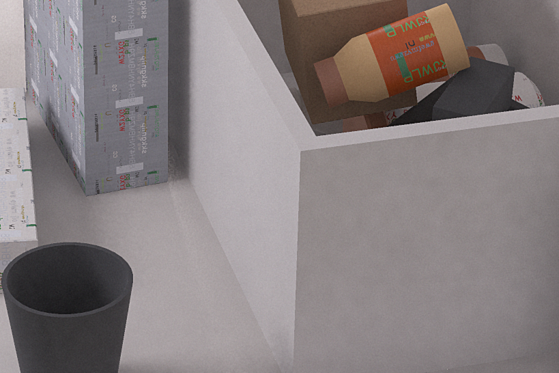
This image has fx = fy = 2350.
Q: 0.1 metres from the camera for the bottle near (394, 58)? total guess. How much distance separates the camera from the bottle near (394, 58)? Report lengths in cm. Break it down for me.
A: Real size ≈ 9.2 cm
Opposite edges: (321, 85), (460, 34)
Size in pixels = √((460 − 321)² + (85 − 34)²) = 148 px
Distance from the camera = focal length × real size / size in pixels = 2350 × 9.2 / 148 = 146.1 cm
